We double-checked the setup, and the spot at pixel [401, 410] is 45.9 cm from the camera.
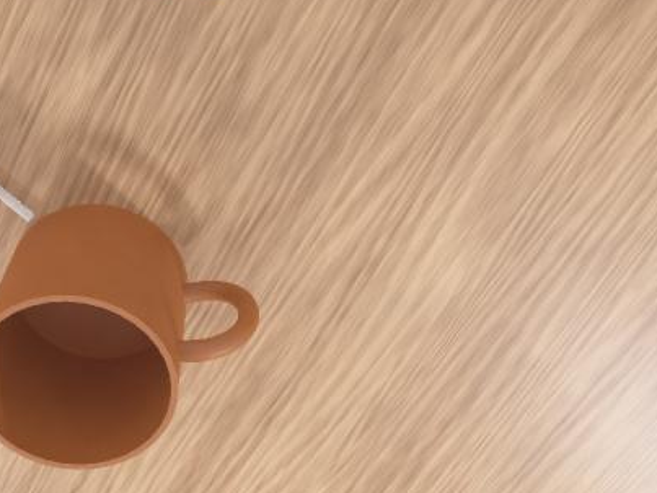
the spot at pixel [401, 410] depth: 45.9 cm
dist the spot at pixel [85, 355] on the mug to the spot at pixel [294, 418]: 10.4 cm
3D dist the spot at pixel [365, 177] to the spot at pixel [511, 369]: 12.3 cm
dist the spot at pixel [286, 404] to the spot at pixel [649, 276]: 17.5 cm
